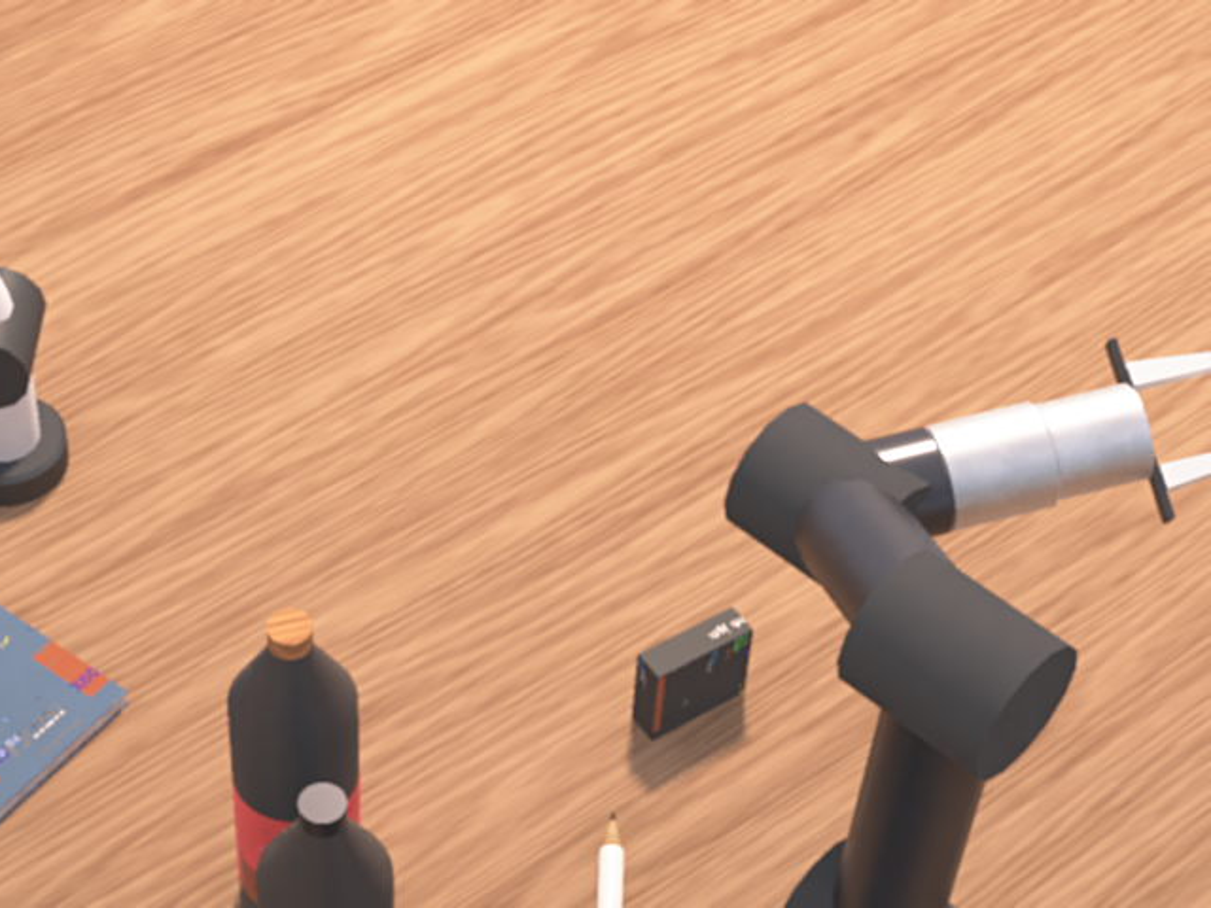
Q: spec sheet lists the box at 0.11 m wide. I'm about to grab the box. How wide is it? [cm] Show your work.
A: Physical span = 11.0 cm (as stated)
There's nothing to calculate: the width is 11.0 cm.
